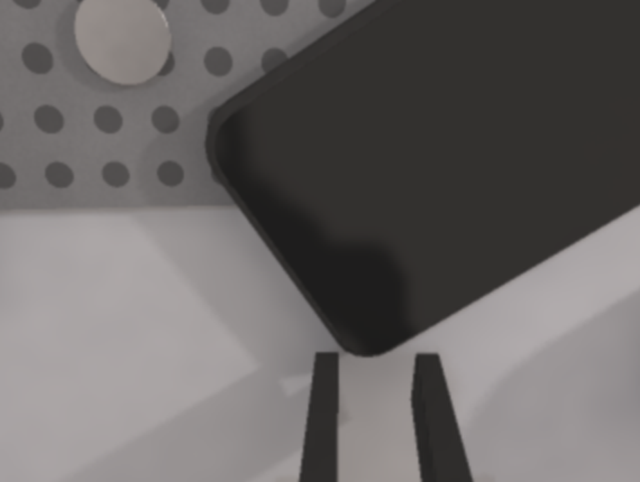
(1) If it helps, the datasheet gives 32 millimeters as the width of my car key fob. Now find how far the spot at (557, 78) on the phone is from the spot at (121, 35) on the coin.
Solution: approx 93 millimeters
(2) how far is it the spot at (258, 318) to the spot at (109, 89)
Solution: approx 67 millimeters
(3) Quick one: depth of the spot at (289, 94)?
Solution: Roughly 124 millimeters from the viewpoint.
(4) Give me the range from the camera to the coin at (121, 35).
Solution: Roughly 121 millimeters from the viewpoint.
